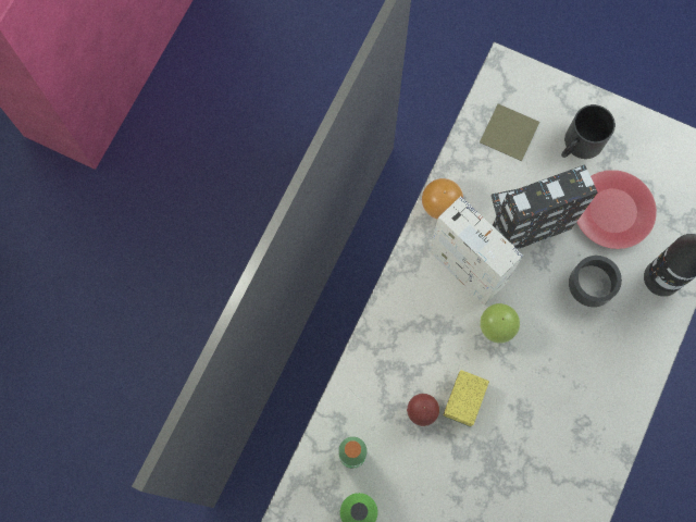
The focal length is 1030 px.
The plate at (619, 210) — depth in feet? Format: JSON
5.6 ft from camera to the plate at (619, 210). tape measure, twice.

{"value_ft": 5.6}

